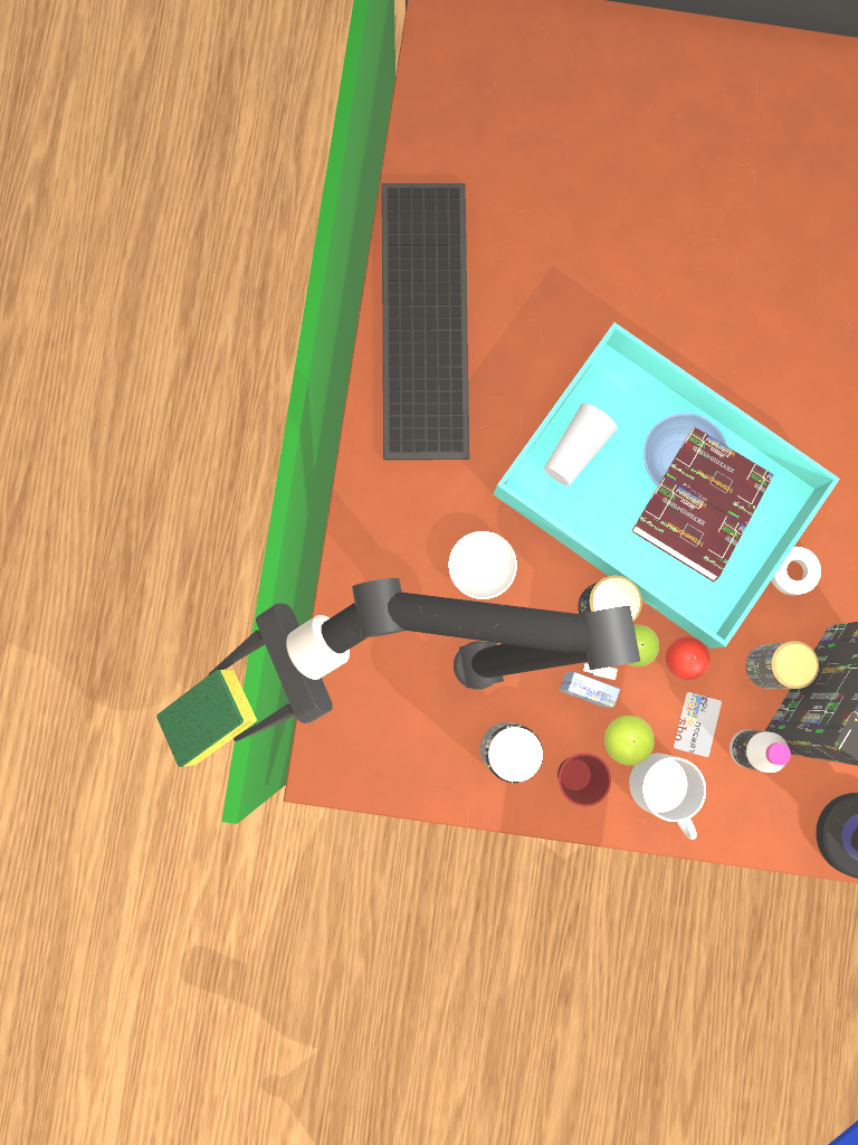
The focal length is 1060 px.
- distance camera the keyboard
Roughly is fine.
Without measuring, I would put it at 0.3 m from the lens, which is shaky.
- 1.6 m
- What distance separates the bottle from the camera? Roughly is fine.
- 1.5 m
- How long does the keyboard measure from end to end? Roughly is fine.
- 0.4 m
